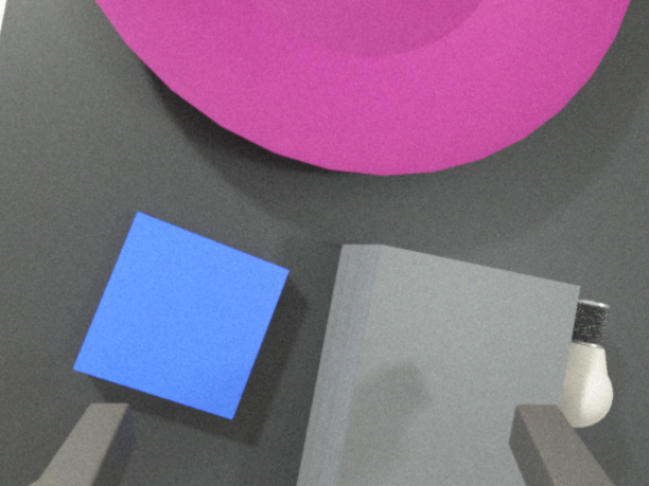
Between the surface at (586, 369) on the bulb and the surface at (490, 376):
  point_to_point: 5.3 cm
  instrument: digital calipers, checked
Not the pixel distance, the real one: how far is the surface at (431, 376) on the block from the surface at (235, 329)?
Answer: 6.6 cm
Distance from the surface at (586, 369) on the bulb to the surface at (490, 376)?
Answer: 5.3 cm
